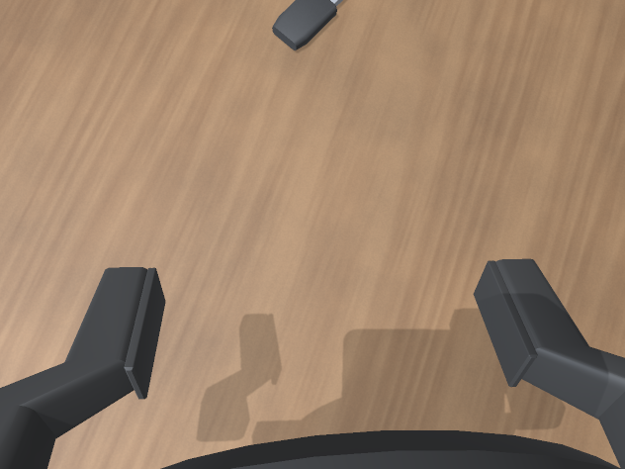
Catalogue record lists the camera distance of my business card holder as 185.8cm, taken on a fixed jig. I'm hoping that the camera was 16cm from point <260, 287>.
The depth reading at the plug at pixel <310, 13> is 22.1cm.
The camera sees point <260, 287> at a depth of 20.3cm.
